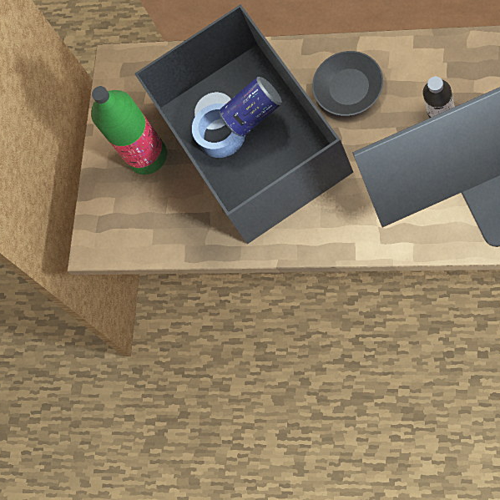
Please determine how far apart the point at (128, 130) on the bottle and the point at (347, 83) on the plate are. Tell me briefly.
Looks like 0.48 m.
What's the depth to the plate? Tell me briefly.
The plate sits about 2.66 m away.
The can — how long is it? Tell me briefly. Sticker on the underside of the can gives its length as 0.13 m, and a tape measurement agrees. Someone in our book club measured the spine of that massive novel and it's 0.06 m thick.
It's 0.13 m long.
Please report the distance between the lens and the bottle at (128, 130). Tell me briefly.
2.62 m from the camera.
